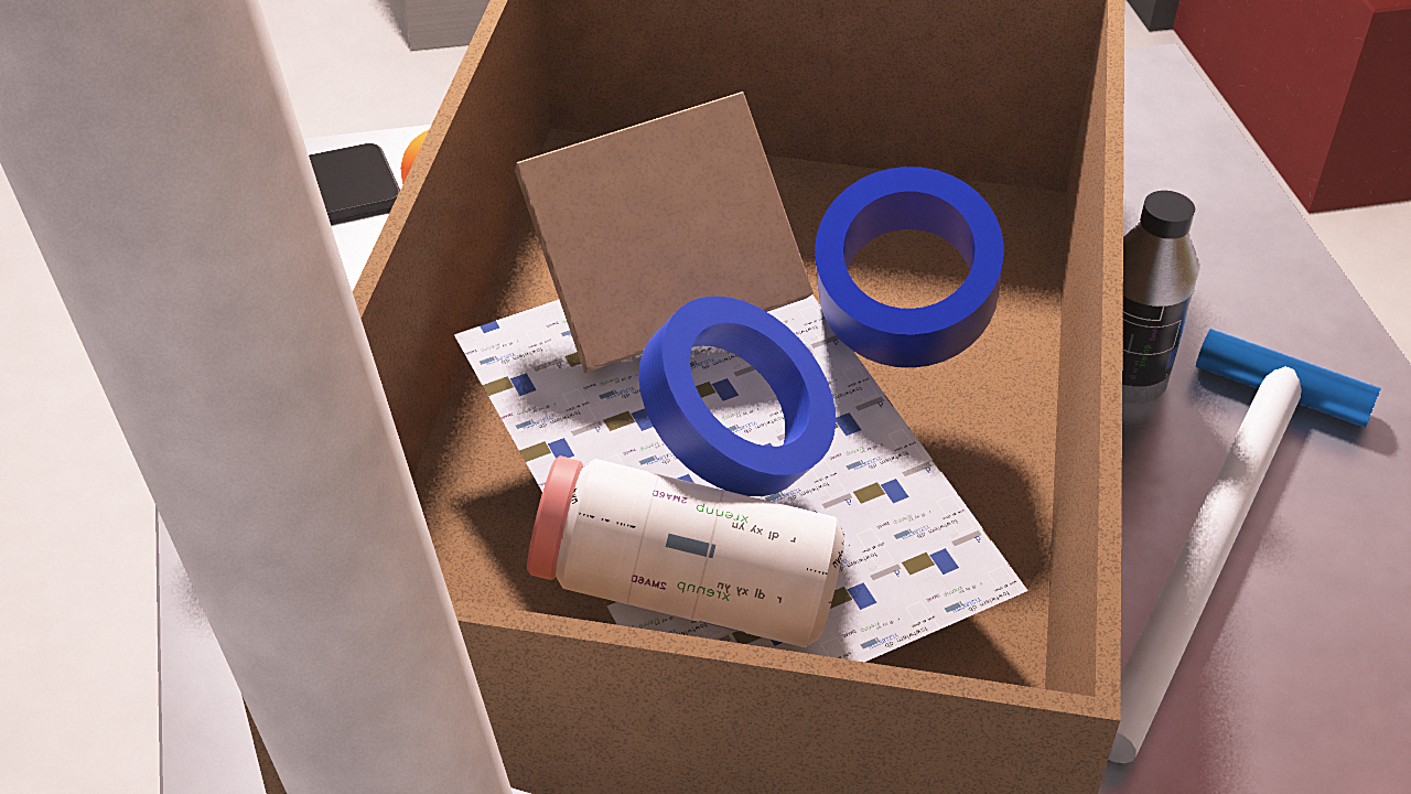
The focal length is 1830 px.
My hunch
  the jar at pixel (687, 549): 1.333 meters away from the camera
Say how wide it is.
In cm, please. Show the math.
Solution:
Distance ≈ 92.5 cm
Endpoints: (670, 614), (701, 486)
Size in the image = sqrt((701 - 670)^2 + (614 - 486)^2) = 132 px
Physical size = distance * size in the image / focal length = 92.5 * 132 / 1830 = 6.7 cm
